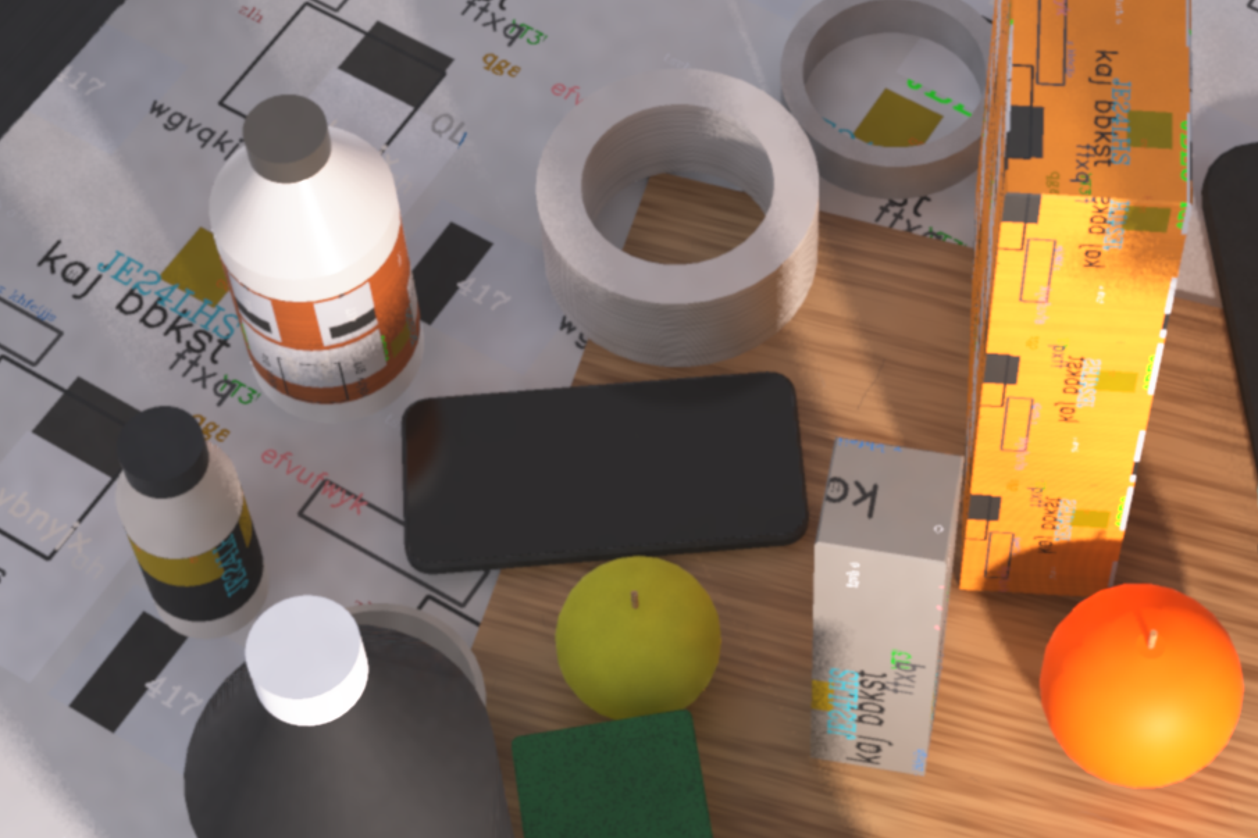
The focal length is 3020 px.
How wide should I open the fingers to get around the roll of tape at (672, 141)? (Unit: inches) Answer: 4.3
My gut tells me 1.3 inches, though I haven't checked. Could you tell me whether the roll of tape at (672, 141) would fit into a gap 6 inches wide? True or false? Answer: True
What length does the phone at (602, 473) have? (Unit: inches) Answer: 6
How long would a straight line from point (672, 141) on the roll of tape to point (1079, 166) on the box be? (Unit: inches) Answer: 13.3
